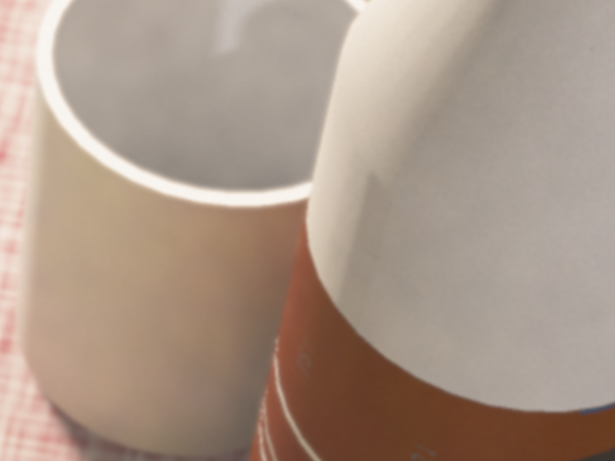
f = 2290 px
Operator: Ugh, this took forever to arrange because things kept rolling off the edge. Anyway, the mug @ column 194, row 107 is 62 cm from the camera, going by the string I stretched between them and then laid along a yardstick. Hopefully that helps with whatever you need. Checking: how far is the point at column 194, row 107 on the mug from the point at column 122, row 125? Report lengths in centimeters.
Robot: 2
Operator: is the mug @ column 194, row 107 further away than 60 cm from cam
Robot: Yes.
